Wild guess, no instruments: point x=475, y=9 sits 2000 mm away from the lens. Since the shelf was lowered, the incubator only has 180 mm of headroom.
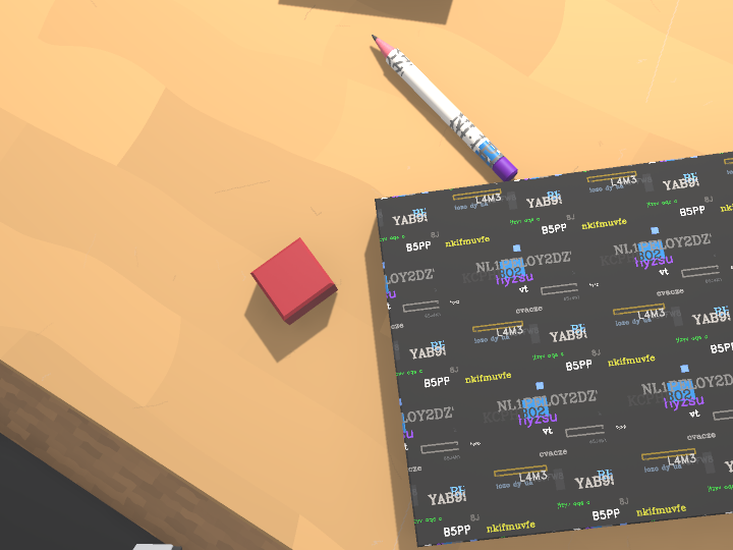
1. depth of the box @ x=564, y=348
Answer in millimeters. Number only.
310
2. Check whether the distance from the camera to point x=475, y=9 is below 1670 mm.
yes
